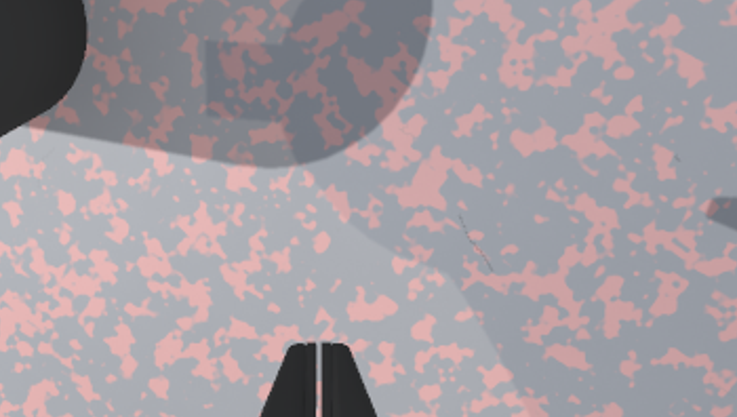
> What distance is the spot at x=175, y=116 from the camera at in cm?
about 22.8 cm
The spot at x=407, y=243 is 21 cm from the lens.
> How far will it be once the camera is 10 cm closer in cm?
11 cm
